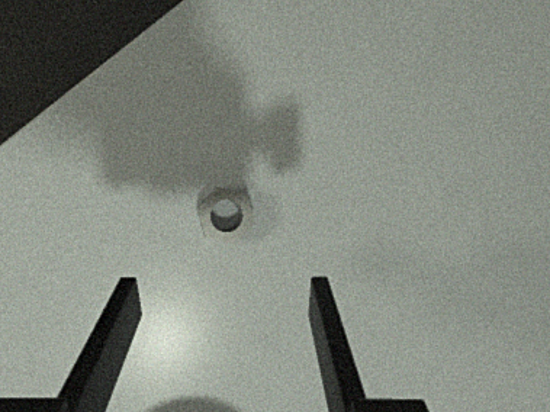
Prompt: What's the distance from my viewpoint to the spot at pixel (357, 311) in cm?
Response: approximately 27.3 cm

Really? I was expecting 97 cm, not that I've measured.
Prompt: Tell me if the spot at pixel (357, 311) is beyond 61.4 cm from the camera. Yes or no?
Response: no

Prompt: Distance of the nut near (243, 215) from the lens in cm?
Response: approximately 23.2 cm

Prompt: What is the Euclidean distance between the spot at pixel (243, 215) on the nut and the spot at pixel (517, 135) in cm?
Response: approximately 22.3 cm

